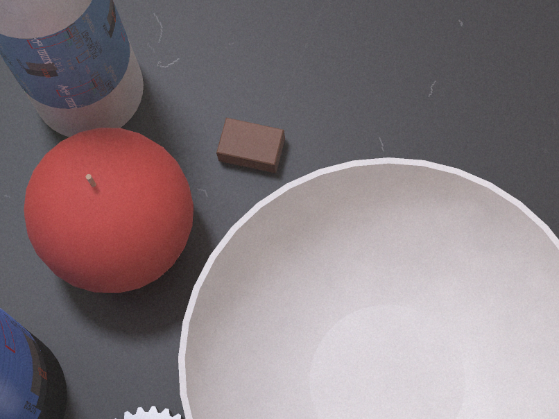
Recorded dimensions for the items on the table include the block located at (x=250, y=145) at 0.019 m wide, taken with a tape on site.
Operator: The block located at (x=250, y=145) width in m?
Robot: 0.019 metres
